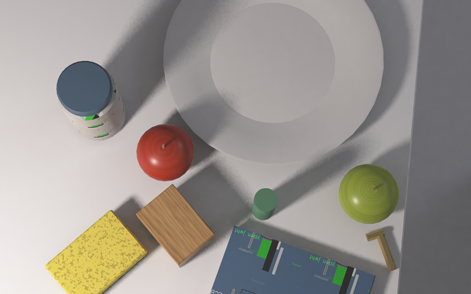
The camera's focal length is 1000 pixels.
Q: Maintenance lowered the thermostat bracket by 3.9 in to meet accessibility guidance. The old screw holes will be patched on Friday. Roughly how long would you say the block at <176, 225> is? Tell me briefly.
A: Maybe 3 in.
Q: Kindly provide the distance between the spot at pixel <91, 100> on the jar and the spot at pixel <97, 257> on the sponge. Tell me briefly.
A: ~7.3 in
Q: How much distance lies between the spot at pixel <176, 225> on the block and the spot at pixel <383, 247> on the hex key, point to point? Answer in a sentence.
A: I'd say 9.4 in.
